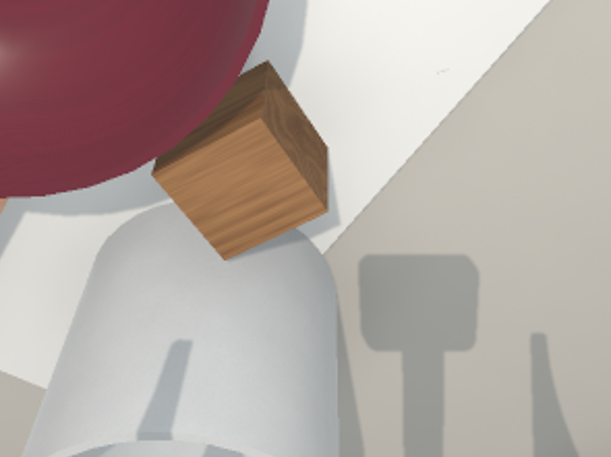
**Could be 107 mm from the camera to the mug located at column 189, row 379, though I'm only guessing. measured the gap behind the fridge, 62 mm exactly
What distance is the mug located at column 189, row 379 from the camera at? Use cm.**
21.2 centimeters

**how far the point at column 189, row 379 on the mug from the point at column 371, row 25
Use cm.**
11.5 centimeters

